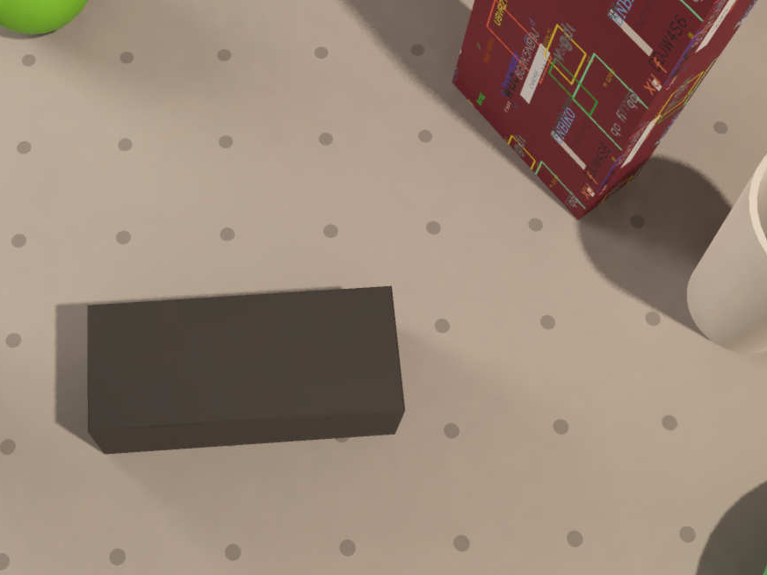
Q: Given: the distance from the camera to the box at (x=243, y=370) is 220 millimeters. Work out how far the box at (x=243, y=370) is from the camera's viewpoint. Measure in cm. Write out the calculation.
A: Distance from the camera = 22.0 cm (as stated)
So the depth is 22.0 cm.
